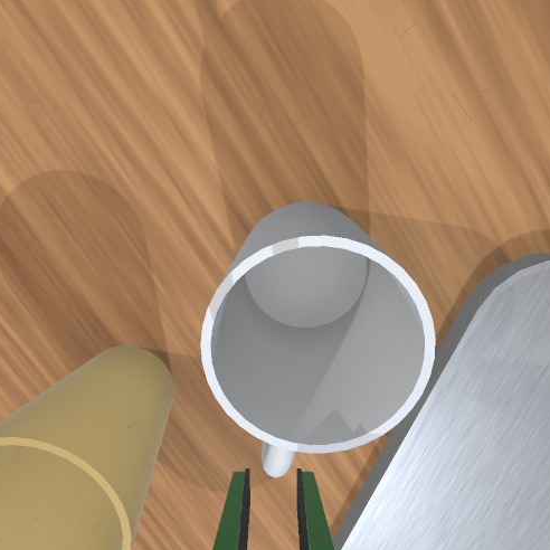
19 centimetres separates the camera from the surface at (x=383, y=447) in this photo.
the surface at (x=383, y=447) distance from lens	19 centimetres
